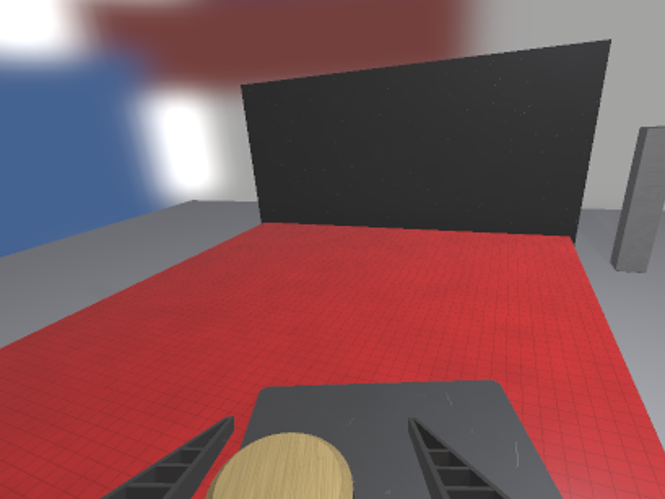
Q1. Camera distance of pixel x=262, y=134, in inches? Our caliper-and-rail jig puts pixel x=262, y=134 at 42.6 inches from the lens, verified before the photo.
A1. 42.6

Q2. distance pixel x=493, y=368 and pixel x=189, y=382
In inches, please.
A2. 14.4

